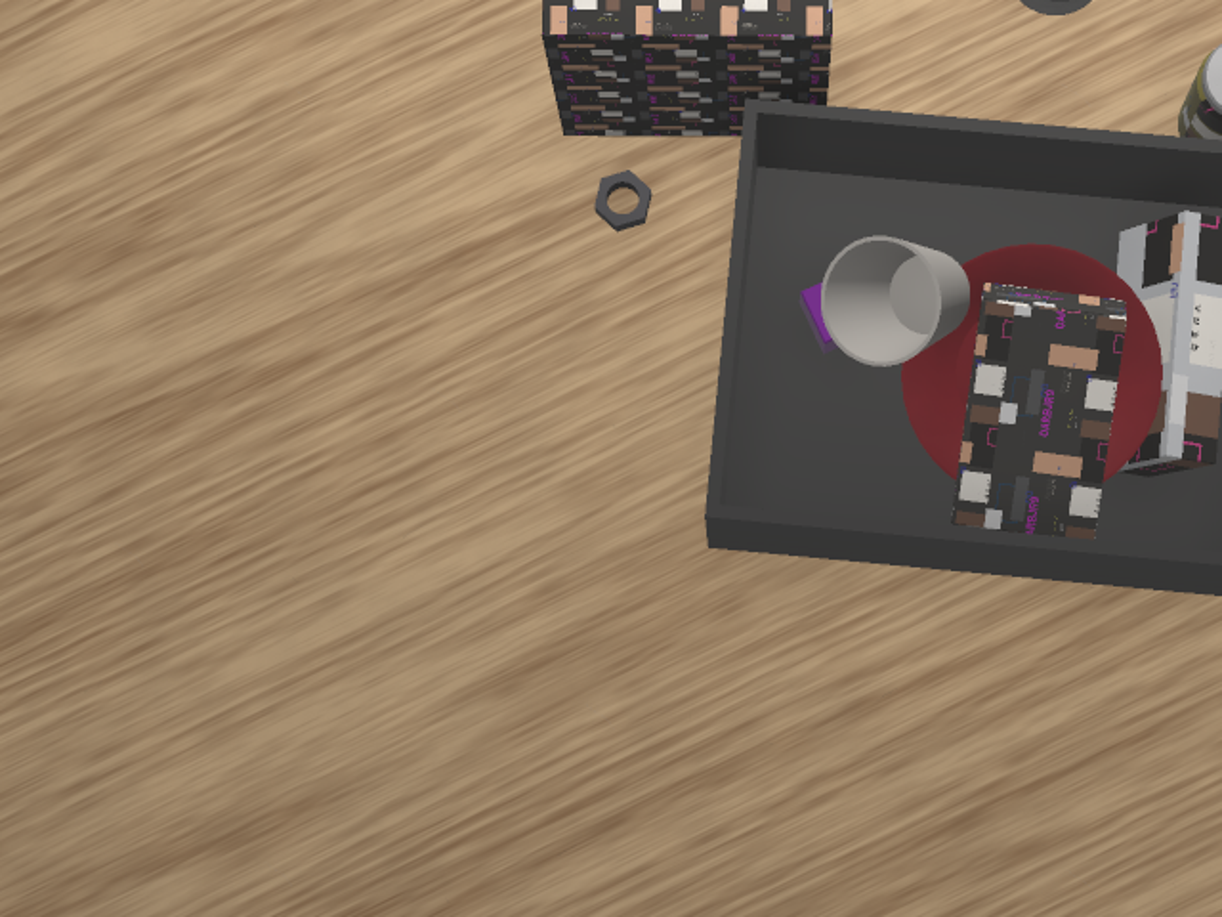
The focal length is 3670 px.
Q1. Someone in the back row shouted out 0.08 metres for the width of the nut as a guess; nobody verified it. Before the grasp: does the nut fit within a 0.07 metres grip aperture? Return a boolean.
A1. True

